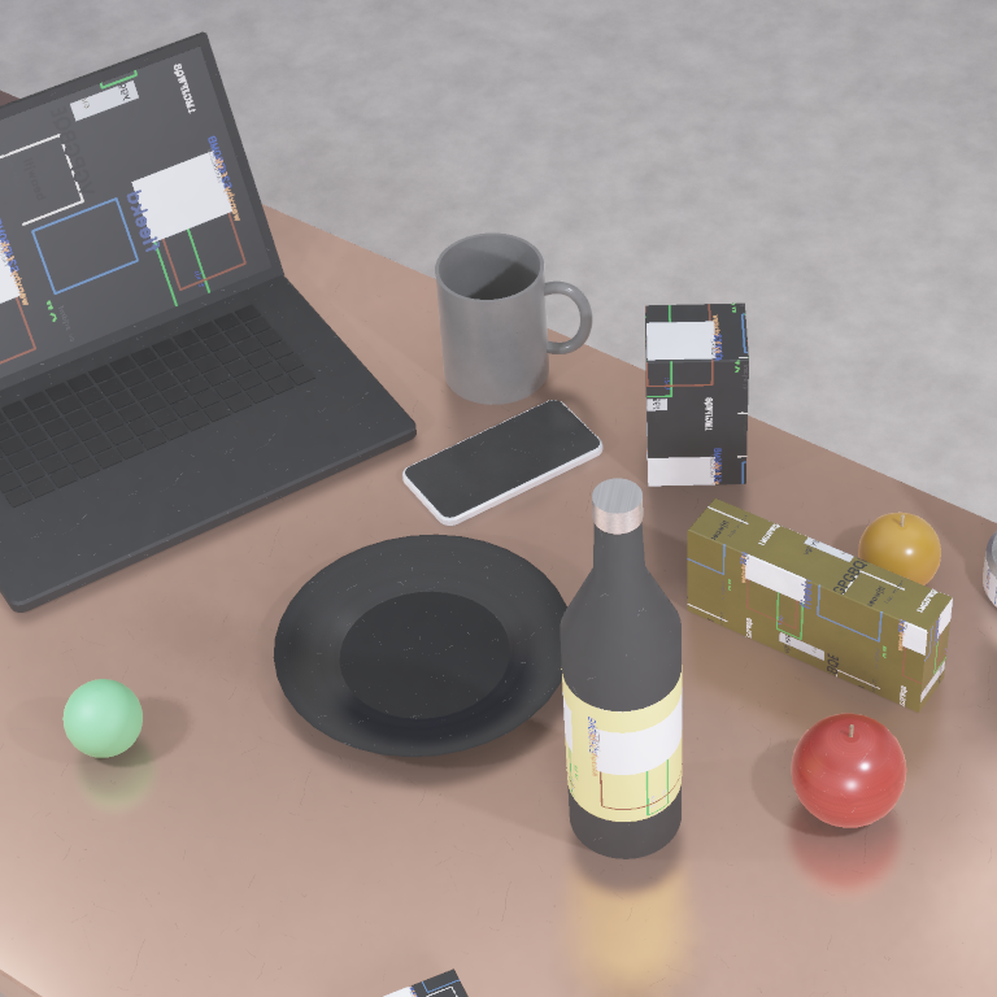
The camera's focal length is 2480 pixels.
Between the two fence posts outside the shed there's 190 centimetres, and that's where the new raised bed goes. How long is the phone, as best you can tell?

15 centimetres

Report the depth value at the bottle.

153 centimetres

